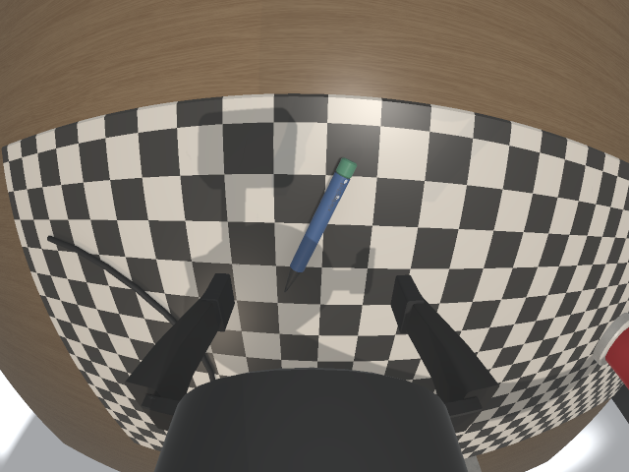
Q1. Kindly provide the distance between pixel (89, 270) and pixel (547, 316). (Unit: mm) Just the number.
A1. 449

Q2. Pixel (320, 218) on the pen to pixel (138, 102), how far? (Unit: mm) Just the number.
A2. 1043

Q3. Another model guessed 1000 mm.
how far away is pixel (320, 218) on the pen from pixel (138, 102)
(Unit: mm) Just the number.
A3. 1043

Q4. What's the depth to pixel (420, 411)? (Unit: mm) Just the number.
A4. 46

